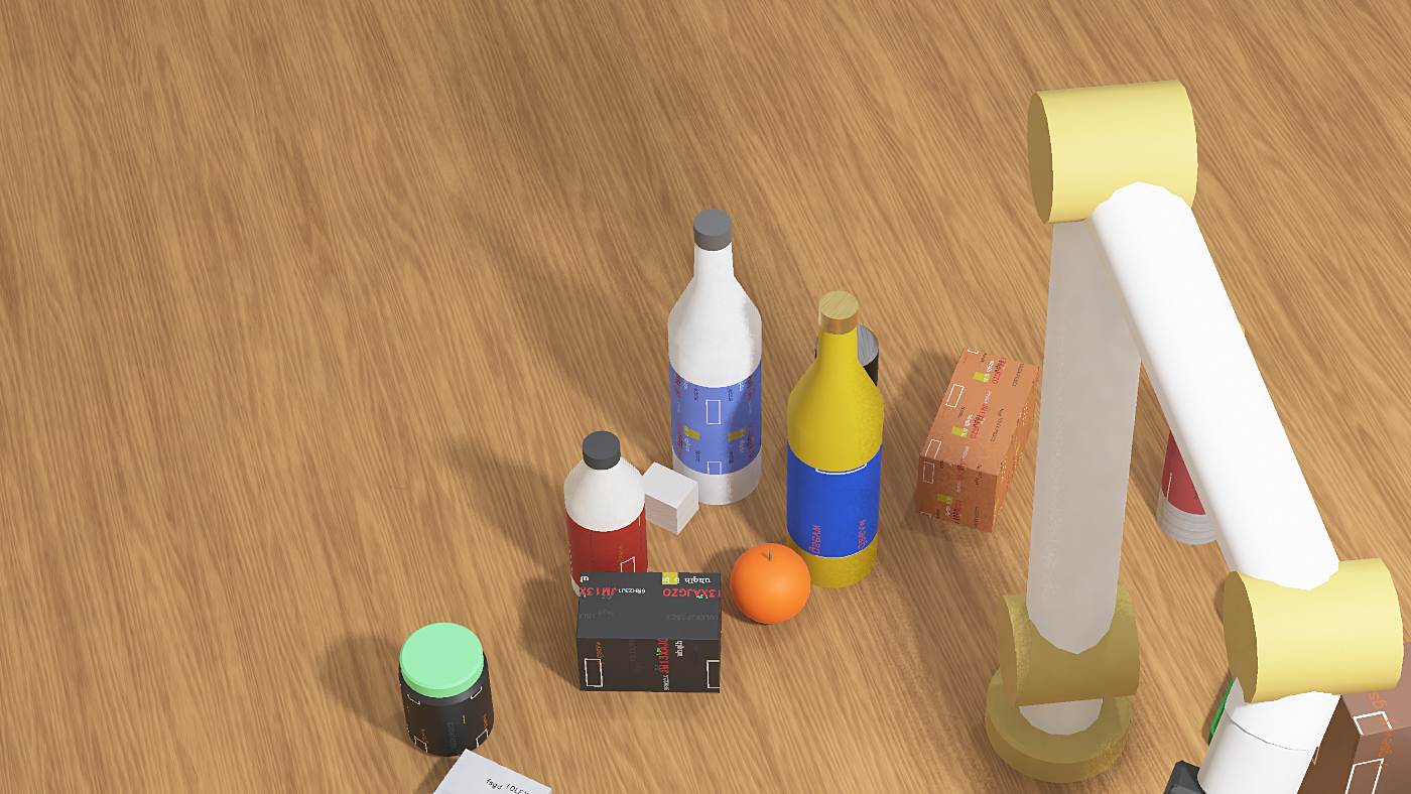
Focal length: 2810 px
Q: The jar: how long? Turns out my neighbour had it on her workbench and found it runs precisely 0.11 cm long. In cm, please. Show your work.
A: 0.11 cm can't be right, so I'll go by the picture.
Distance ≈ 220.2 cm
Edges: (435, 623), (456, 755)
Apparent size = sqrt((456 - 435)^2 + (755 - 623)^2) = 134 px
Actual size = distance * apparent size / focal length = 220.2 * 134 / 2810 = 10.5 cm
